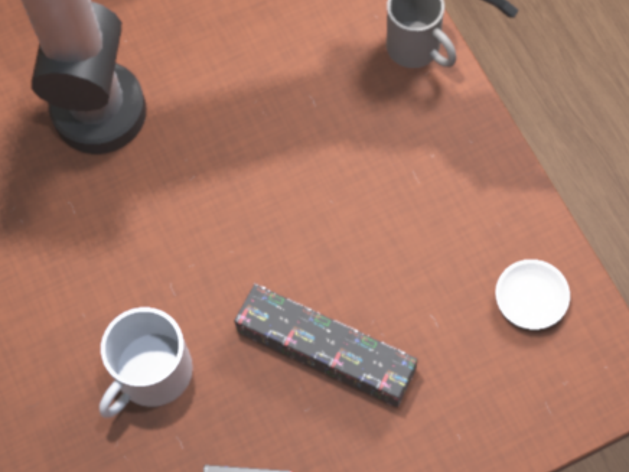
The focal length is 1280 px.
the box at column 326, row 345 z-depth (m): 1.39
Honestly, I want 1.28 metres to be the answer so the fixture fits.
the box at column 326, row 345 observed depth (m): 1.39
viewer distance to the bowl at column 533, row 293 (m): 1.44
